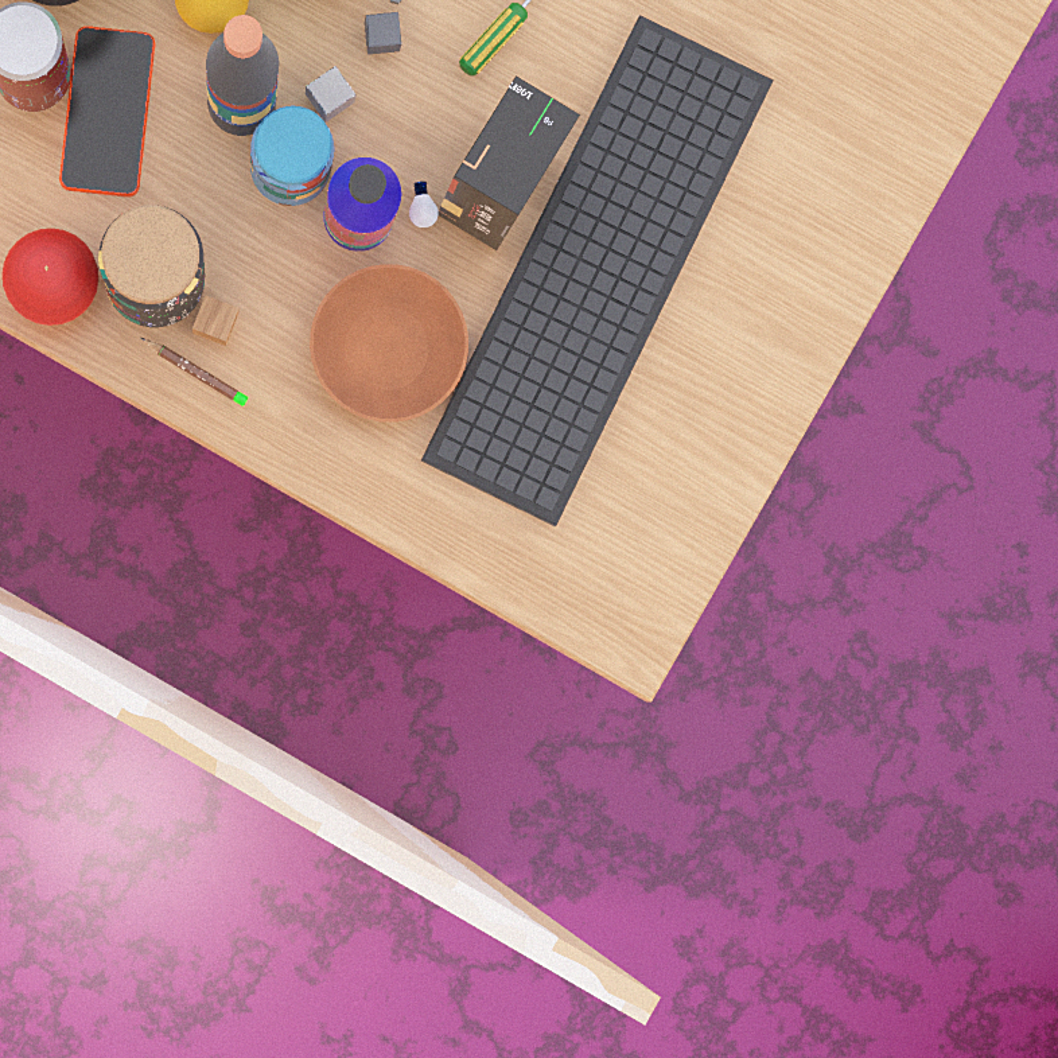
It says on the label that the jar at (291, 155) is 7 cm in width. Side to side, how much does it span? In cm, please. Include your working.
Actual size ~ 7.0 cm (from the question)
No estimate is needed, so the answer is 7.0 cm.
